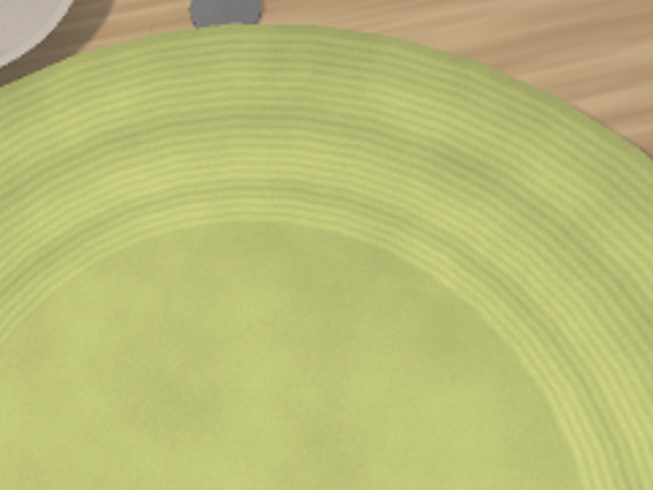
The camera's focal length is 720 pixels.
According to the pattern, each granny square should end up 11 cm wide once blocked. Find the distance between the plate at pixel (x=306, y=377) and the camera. 17.9 cm.
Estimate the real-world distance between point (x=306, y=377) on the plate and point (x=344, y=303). 2.2 cm.
